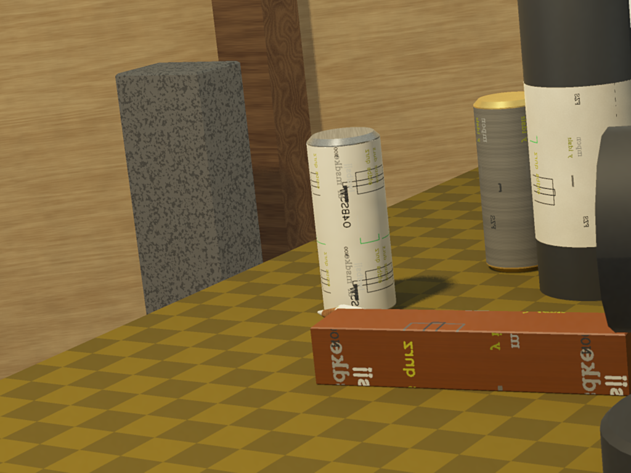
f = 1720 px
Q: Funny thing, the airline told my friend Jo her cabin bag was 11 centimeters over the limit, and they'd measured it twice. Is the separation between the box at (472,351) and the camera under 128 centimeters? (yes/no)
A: Yes.
